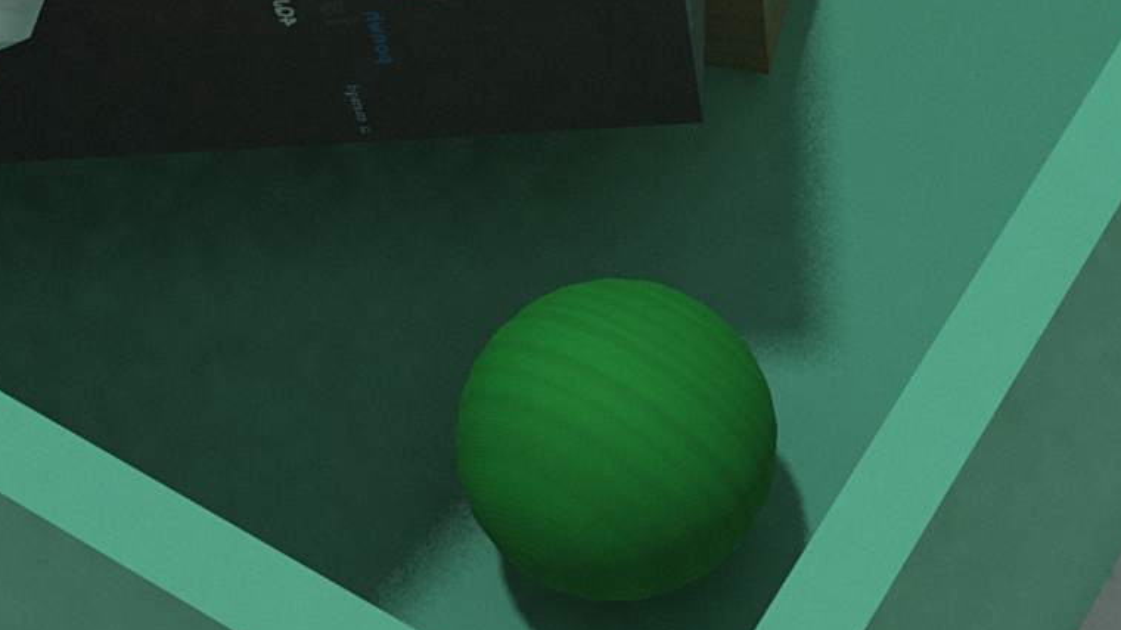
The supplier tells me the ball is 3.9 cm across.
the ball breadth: 3.9 cm
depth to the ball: 27.5 cm
